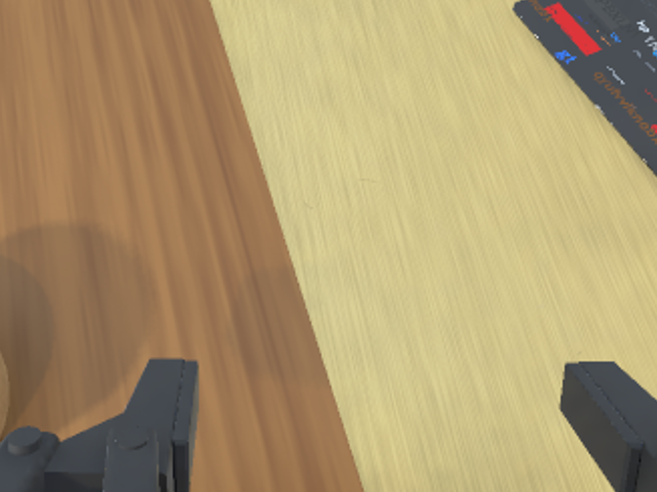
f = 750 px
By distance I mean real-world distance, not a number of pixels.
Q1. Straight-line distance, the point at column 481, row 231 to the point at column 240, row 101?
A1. I get 78 millimeters.

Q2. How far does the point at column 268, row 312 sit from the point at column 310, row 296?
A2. roughly 12 millimeters

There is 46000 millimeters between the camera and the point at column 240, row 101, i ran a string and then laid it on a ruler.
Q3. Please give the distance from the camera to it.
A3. Roughly 218 millimeters. The 46000 millimeters figure must have the wrong number or unit.

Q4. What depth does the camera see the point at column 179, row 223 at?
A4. Somewhere near 199 millimeters.

